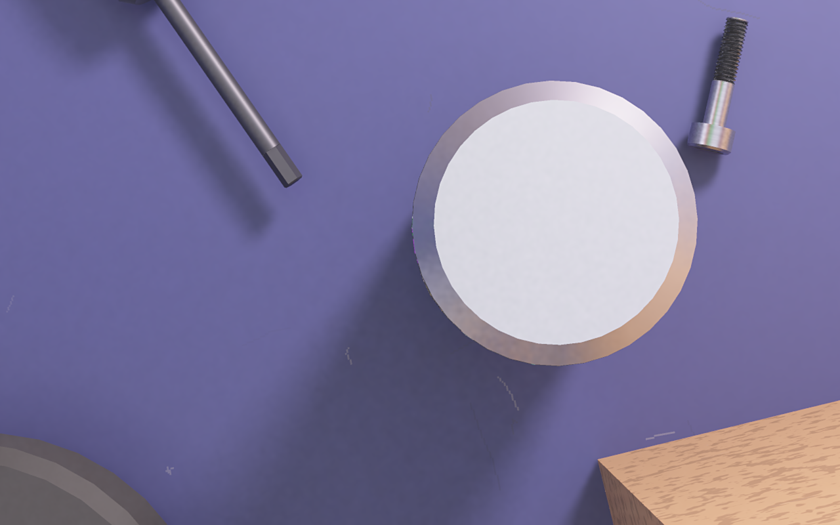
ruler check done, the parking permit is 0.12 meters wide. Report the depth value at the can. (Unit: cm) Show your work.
Physical span ≈ 5.3 cm
Endpoints: (424, 167), (685, 279)
Span in pixels = sqrt((685 - 424)^2 + (279 - 167)^2) = 284 px
Focal length ≈ 1800 px
Distance from the camera = focal length * physical span / span in pixels = 1800 * 5.3 / 284 = 33.6 cm
